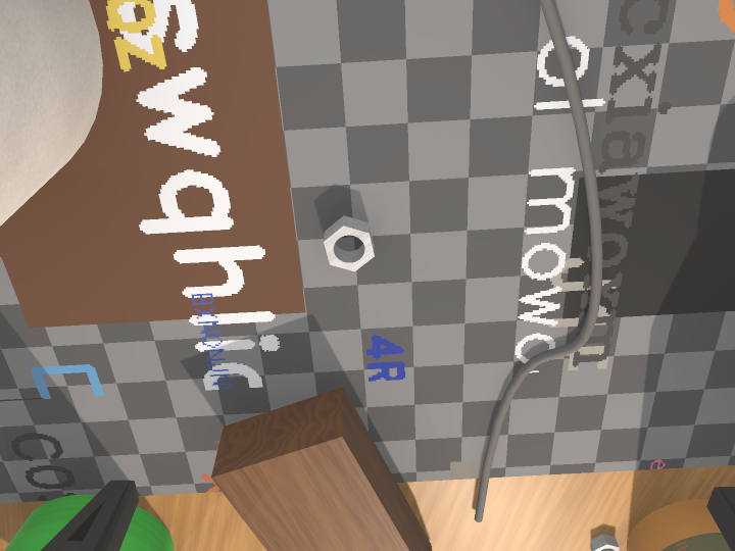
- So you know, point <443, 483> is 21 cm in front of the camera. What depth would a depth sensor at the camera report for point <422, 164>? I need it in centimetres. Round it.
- around 15 cm
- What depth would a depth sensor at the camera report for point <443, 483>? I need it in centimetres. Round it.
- 21 cm
